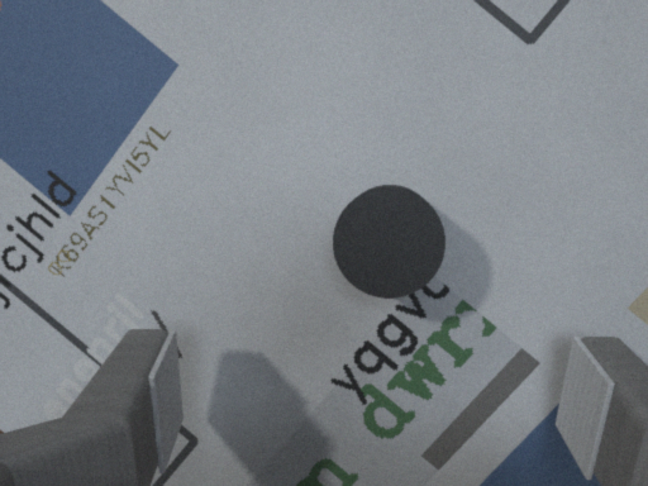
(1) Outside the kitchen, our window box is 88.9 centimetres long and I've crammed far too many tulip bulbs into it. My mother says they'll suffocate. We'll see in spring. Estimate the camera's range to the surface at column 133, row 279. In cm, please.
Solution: 12.1
